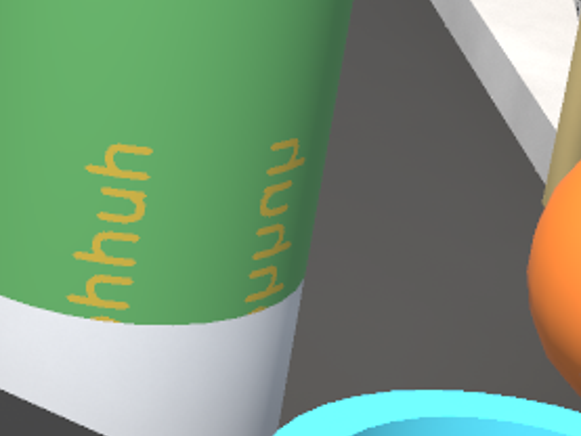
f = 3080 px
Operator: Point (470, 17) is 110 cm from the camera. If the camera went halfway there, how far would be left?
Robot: 55 cm
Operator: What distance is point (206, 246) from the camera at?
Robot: approximately 74.5 cm
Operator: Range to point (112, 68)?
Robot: approximately 72.1 cm
